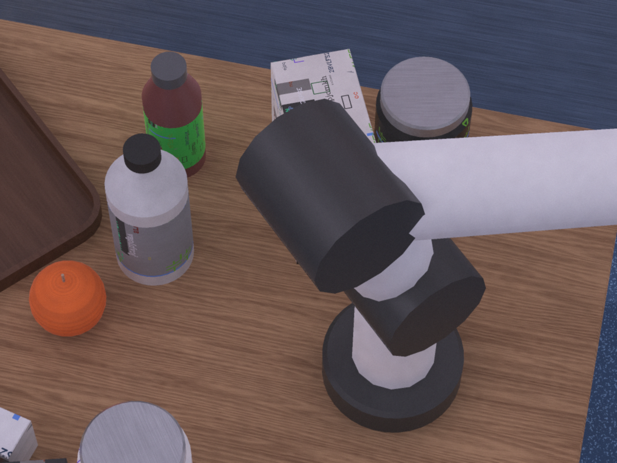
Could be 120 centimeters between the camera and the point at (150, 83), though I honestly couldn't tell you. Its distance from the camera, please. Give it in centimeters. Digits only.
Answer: 156.3
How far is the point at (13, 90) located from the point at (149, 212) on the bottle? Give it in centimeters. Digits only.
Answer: 25.4
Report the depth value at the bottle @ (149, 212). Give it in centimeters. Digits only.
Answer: 149.4
